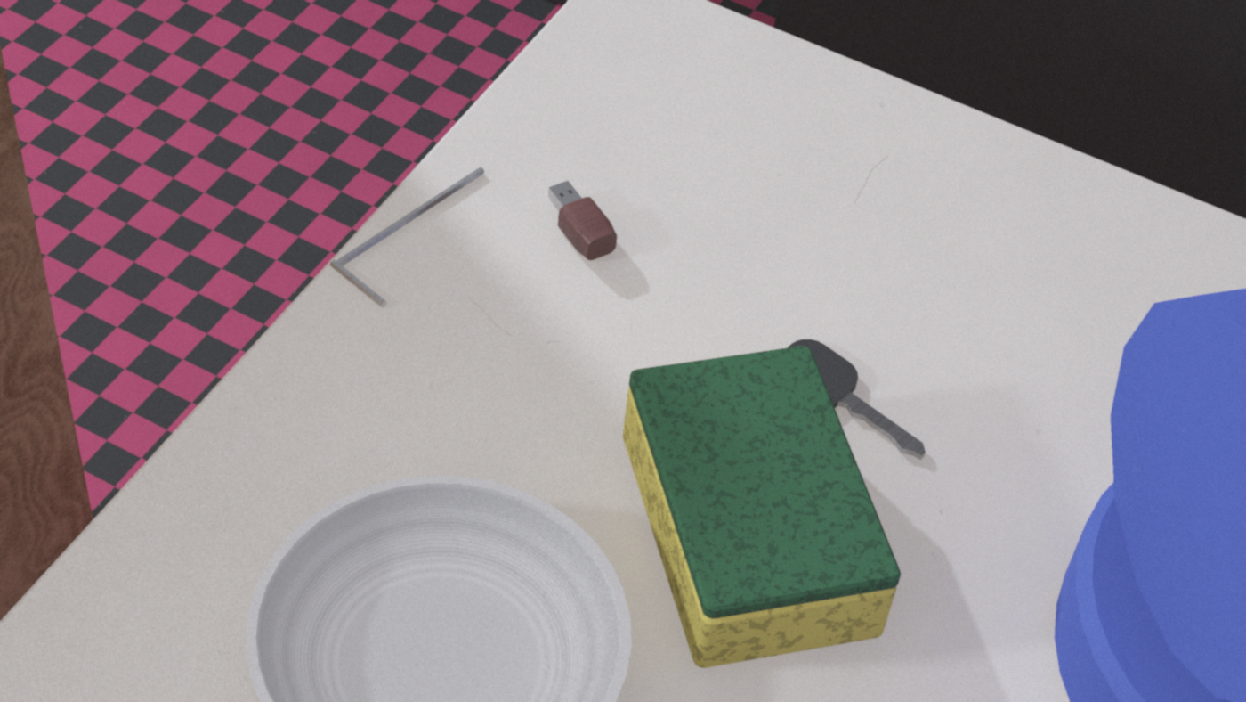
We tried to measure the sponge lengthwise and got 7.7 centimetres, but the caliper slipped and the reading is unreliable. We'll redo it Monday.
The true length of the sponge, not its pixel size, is 9.7 centimetres.
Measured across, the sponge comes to 6.6 centimetres.
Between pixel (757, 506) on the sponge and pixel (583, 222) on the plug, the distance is 14.8 centimetres.
